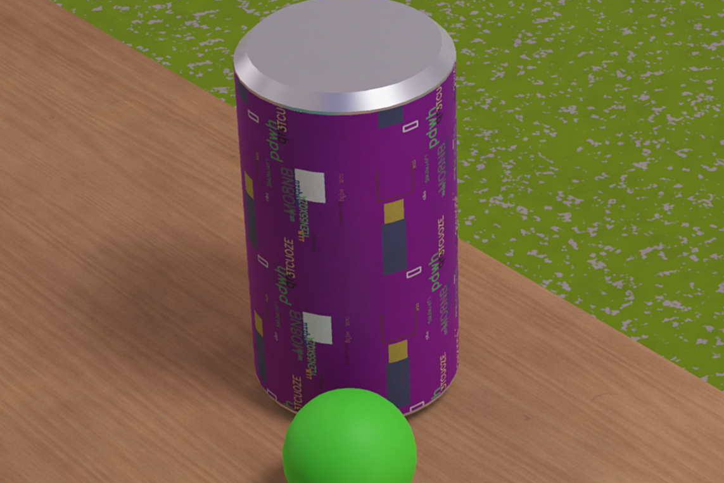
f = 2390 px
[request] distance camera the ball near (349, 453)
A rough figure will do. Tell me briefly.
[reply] 69 centimetres, roughly.
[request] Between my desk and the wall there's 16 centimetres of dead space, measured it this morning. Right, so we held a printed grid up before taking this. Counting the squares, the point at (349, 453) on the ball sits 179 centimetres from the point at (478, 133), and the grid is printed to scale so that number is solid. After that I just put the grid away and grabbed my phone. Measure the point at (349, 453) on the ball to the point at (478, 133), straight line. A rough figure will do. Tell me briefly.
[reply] Straight line: 179 centimetres.
